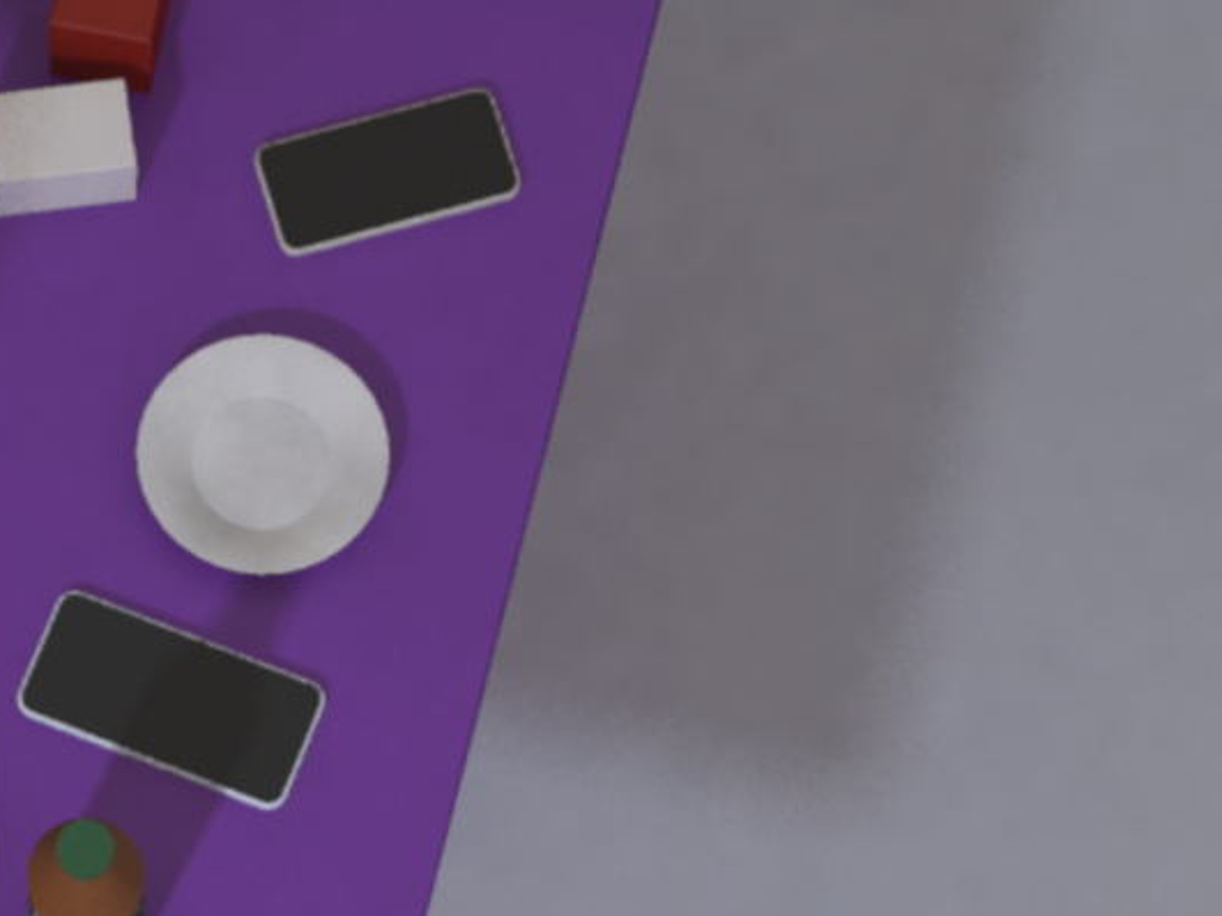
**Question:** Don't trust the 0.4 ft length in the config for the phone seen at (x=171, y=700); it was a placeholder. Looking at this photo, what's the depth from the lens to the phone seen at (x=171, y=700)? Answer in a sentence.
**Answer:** The distance from the camera to the phone seen at (x=171, y=700) is 10.6 ft.

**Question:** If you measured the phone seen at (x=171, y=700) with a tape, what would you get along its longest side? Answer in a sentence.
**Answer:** The overall length of the phone seen at (x=171, y=700) works out to 0.5 ft.

